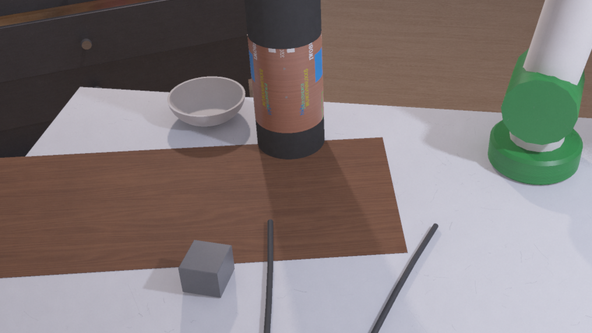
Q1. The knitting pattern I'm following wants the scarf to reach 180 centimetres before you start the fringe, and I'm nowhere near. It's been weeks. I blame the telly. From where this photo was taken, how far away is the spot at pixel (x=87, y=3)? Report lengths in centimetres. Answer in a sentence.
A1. The z-distance from the camera to the spot at pixel (x=87, y=3) is 214.2 centimetres.

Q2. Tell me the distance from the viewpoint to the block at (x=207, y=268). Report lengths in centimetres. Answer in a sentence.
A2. The camera sees the block at (x=207, y=268) at a depth of 77.6 centimetres.

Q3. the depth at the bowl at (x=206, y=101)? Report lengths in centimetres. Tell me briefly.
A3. The scene depth at the bowl at (x=206, y=101) is 109.4 centimetres.

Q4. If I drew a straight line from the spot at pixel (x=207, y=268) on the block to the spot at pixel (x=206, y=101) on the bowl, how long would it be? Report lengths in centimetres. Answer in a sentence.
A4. A string stretched from the spot at pixel (x=207, y=268) on the block to the spot at pixel (x=206, y=101) on the bowl would measure 37.4 centimetres.

